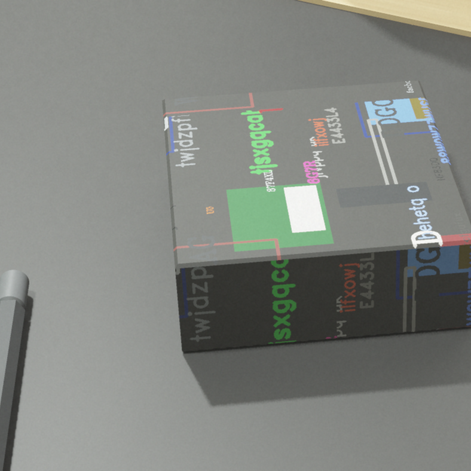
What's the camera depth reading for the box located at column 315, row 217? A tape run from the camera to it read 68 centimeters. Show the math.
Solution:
Depth = 68.0 cm (as stated)
So the depth is 68.0 cm.
